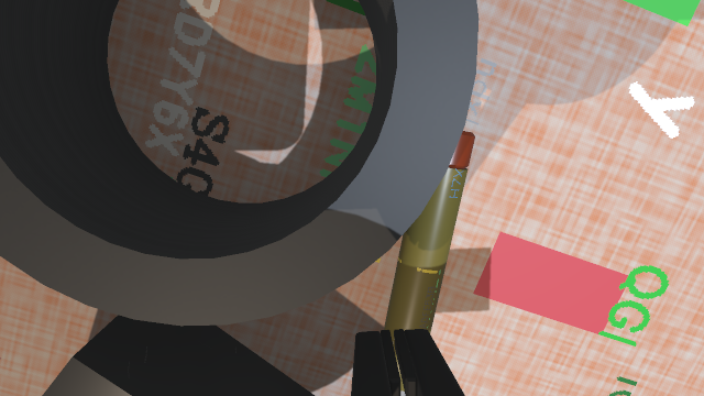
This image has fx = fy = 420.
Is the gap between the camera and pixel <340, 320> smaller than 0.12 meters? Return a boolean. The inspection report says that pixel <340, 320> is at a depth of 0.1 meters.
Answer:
True.
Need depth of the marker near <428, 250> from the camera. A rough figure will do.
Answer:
0.09 meters from the camera.
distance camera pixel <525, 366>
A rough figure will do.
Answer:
The camera is 0.1 meters from pixel <525, 366>.
